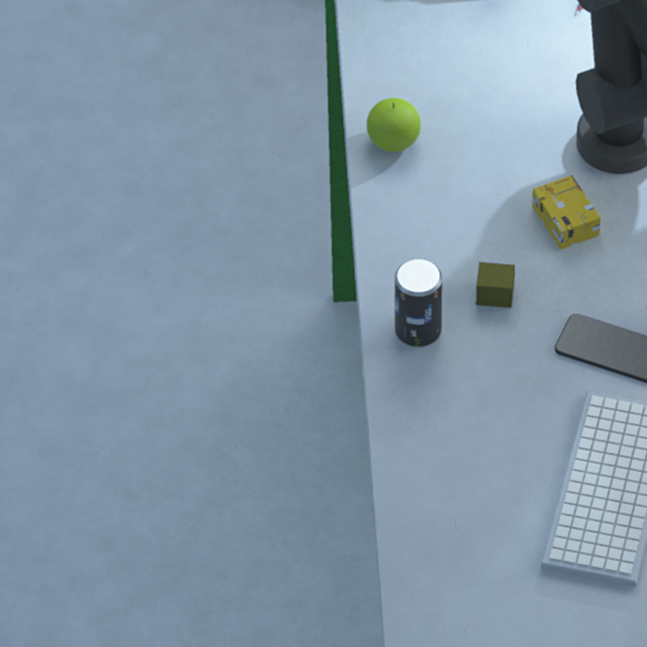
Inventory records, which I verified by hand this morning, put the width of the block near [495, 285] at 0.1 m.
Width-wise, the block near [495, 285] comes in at 0.1 m.
